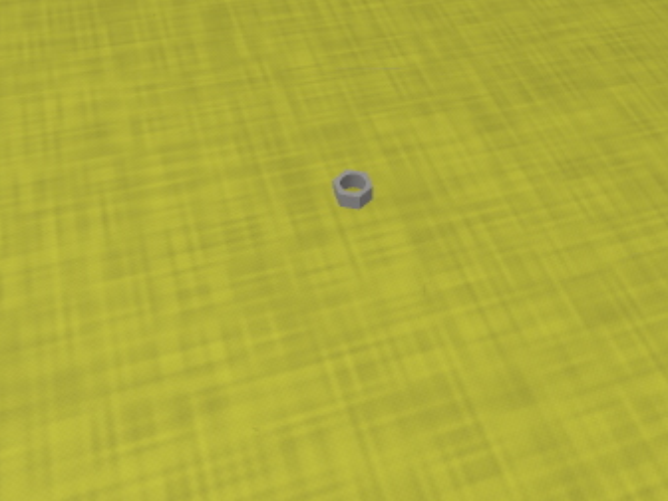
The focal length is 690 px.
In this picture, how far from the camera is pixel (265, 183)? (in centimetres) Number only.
19.7
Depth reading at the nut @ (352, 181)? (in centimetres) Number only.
19.4
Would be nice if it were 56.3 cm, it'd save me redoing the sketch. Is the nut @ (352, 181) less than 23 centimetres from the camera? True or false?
true
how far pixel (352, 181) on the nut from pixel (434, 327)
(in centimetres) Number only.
5.1
